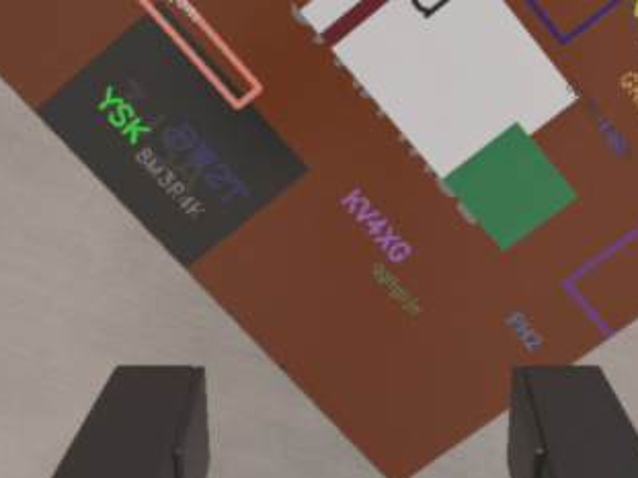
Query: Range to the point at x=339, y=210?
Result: 7.5 inches
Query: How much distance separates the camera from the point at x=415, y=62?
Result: 7.1 inches
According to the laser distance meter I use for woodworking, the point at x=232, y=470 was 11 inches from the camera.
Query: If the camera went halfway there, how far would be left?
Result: 5.5 inches
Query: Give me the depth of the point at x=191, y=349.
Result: 10.5 inches
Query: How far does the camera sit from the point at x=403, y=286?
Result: 8.3 inches
